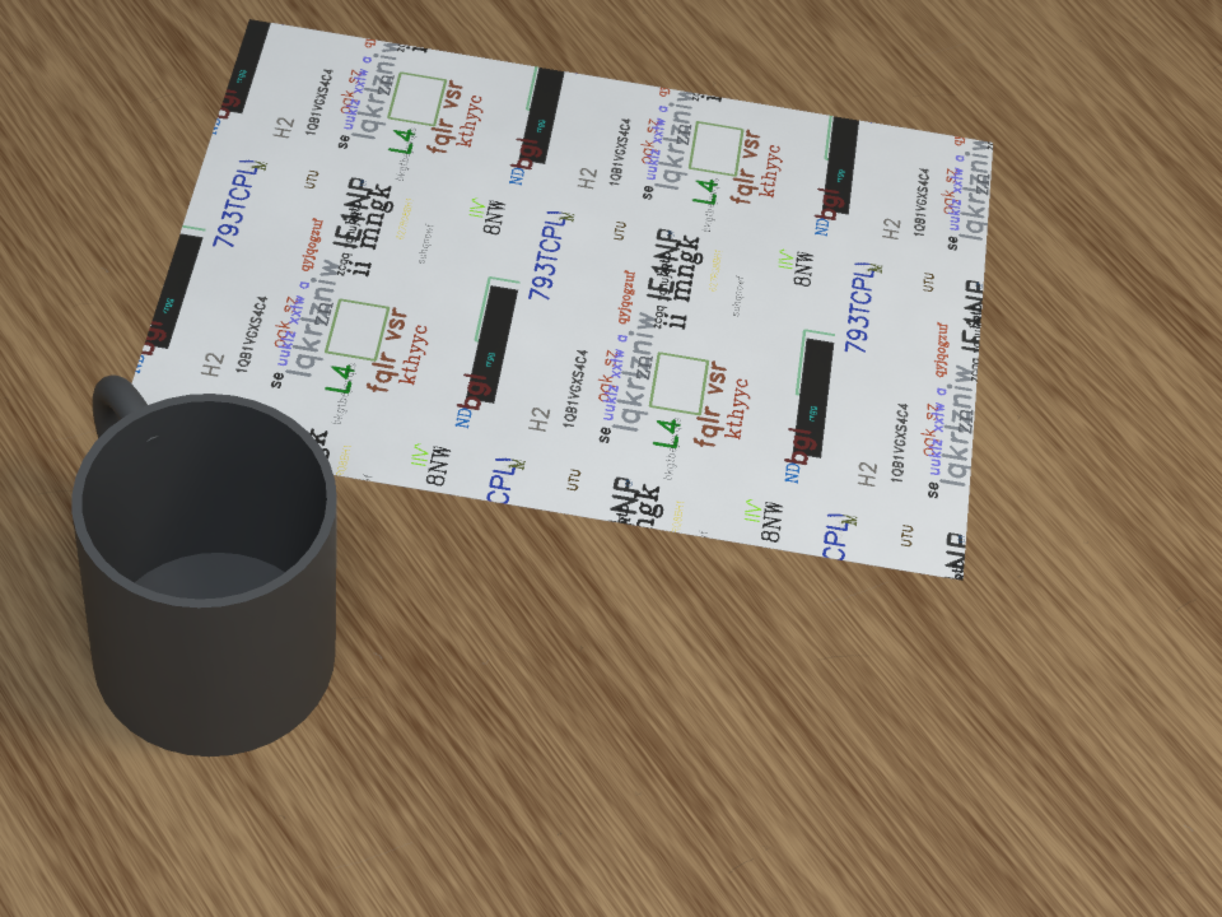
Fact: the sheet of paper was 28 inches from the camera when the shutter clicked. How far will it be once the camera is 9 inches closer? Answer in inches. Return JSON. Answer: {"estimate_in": 19}
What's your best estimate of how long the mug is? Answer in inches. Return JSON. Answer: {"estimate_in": 3.4}
